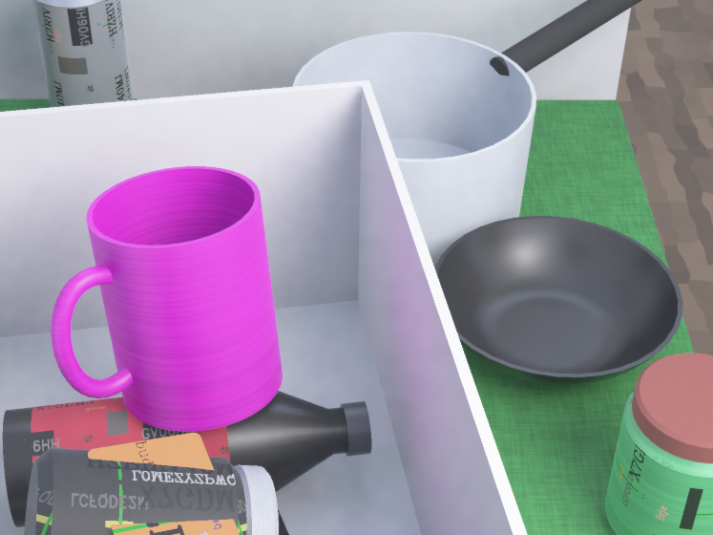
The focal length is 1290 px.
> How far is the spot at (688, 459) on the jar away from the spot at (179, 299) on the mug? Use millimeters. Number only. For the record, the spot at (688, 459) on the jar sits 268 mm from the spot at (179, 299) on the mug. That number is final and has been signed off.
268
